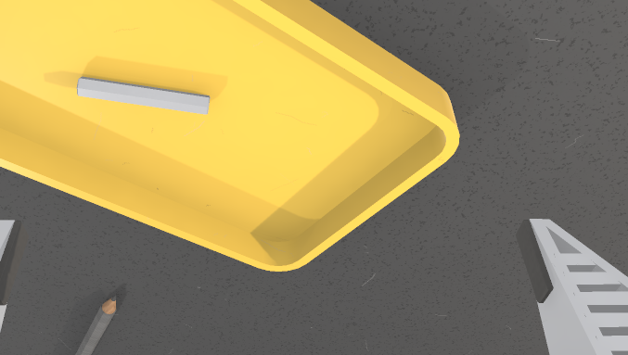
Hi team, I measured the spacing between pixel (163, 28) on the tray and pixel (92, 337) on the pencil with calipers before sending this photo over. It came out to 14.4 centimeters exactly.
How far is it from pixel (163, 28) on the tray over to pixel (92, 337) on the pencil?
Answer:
14.4 centimeters
